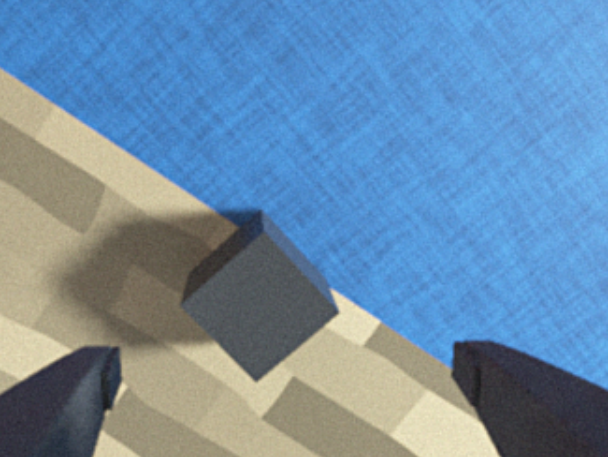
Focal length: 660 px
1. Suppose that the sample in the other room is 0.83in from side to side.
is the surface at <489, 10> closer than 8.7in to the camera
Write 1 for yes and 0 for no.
0
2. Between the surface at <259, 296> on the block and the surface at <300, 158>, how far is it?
2.5in
